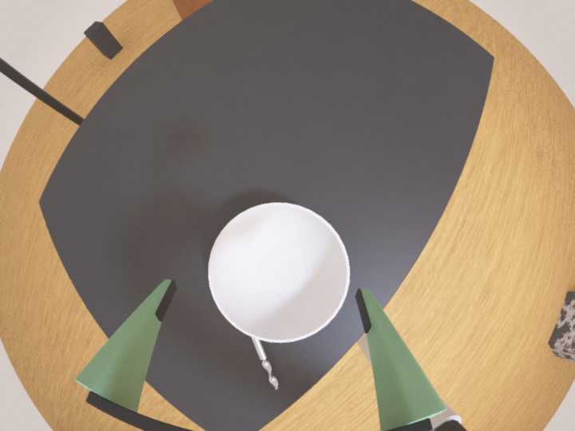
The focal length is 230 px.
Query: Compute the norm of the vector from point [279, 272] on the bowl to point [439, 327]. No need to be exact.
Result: 123 cm
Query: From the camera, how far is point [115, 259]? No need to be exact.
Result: 31 cm
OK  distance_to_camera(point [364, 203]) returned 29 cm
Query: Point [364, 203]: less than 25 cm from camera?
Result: no
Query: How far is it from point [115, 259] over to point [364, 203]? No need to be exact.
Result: 40 cm
